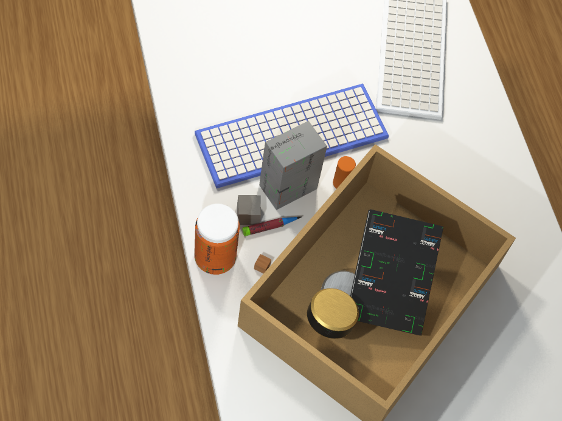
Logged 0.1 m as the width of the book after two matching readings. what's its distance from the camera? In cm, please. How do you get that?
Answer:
True span ≈ 10.0 cm (as stated)
Edges: (357, 264), (431, 280)
Apparent span = √((431 - 357)² + (280 - 264)²) = 76 px
Focal length ≈ 1100 px
Distance from the camera = focal length × true span / apparent span = 1100 × 10.0 / 76 = 144.7 cm
